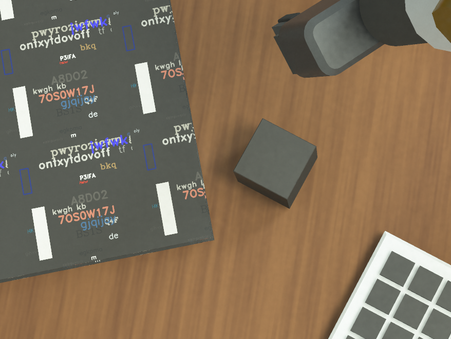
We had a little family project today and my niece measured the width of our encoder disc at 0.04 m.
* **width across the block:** 0.041 m
